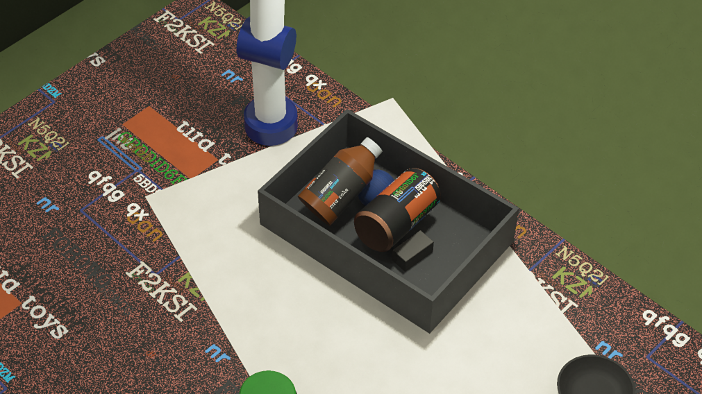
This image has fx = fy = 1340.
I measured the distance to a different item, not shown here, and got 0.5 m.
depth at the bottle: 1.8 m
